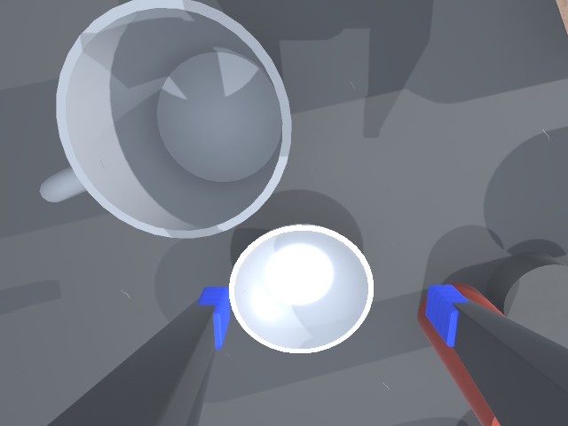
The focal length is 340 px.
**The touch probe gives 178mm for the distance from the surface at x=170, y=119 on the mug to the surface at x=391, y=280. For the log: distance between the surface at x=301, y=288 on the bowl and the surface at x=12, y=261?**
Measured point to point, the surface at x=301, y=288 on the bowl and the surface at x=12, y=261 are 197mm apart.

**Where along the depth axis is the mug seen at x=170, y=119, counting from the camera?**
Along the camera's viewing axis, the mug seen at x=170, y=119 is 200mm out.

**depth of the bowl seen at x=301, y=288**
The bowl seen at x=301, y=288 is at a depth of 233mm.

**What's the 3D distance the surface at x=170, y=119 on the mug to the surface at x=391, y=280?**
The 3D distance between the surface at x=170, y=119 on the mug and the surface at x=391, y=280 comes to 178mm.

